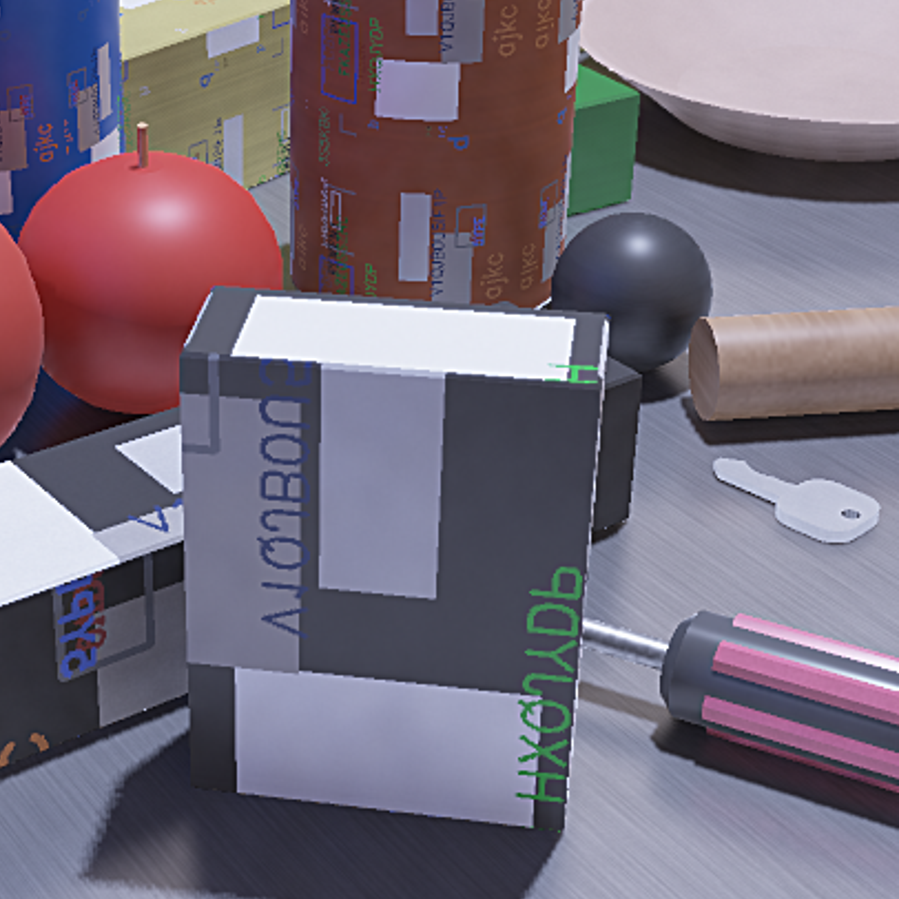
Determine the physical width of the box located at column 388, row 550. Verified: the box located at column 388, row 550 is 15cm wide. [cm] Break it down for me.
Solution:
Real size ≈ 15.0 cm (from the question)
Answer: 15.0 cm
